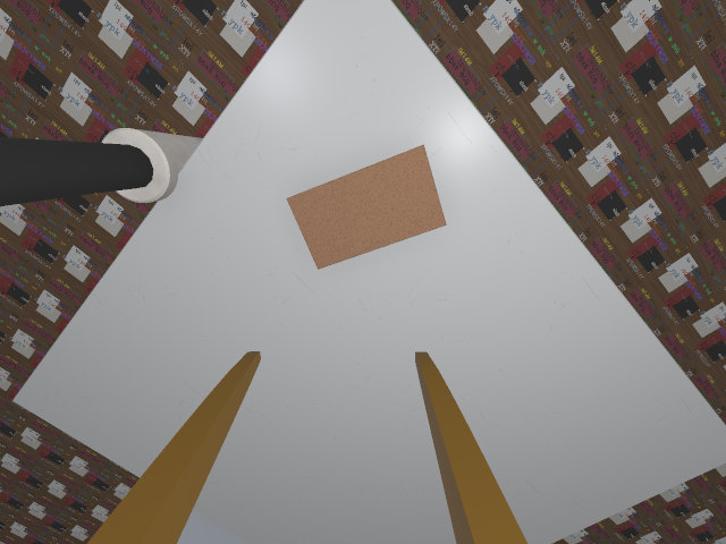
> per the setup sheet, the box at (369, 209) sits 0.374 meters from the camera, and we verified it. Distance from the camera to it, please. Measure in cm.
Depth: 37.4 centimetres.
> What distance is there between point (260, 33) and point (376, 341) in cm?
I get 104.3 centimetres.
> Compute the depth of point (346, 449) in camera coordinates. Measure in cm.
The camera is 55.6 centimetres from point (346, 449).
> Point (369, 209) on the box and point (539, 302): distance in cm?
28.6 centimetres
